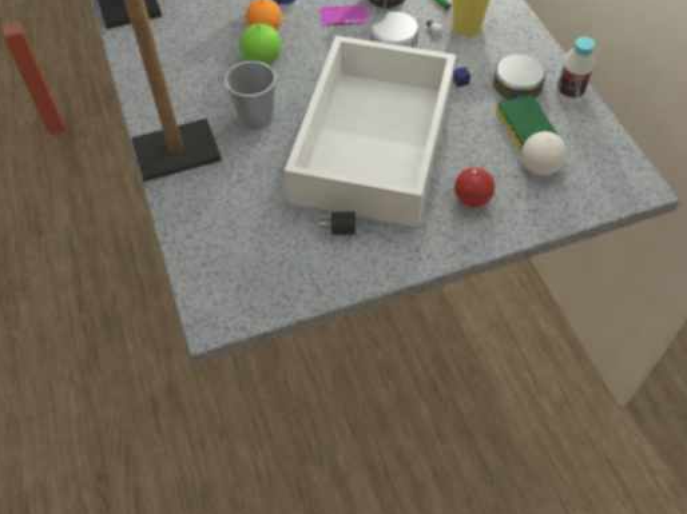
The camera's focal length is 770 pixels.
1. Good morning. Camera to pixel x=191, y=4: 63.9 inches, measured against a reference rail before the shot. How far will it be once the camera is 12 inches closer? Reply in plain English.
That would be 51.9 inches.
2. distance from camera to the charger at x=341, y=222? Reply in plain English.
The depth is 49.6 inches.
